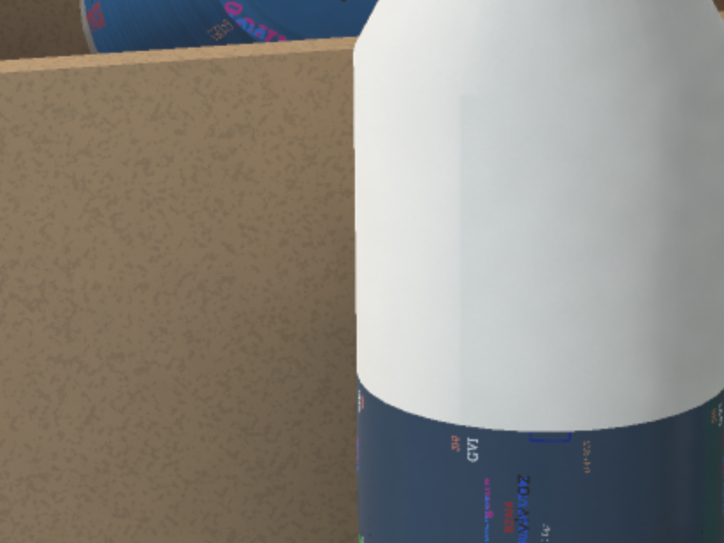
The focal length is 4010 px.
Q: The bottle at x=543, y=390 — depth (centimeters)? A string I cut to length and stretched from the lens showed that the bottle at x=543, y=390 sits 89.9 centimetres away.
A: 89.9
